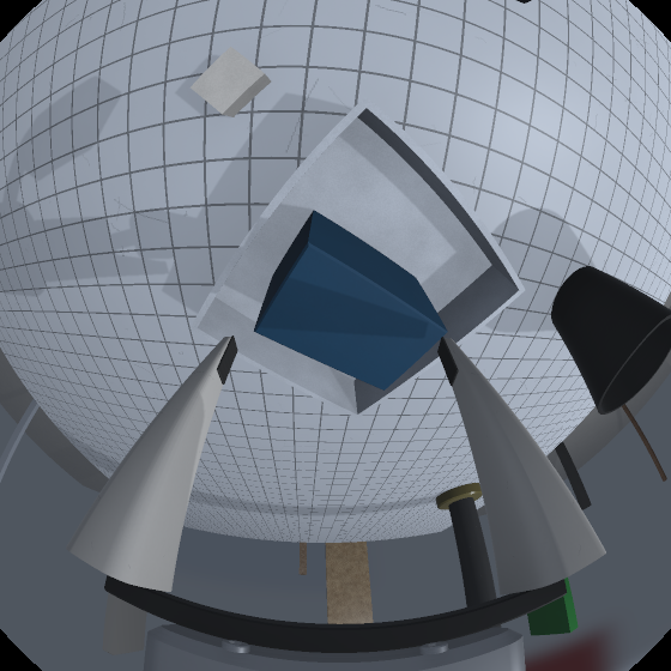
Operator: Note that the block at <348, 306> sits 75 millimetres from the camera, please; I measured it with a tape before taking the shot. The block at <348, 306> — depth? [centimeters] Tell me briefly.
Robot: The block at <348, 306> is at a depth of 7.5 cm.
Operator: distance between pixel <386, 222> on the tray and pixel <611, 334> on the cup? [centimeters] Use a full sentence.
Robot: Taking depth into account, pixel <386, 222> on the tray and pixel <611, 334> on the cup are 11.2 cm apart.
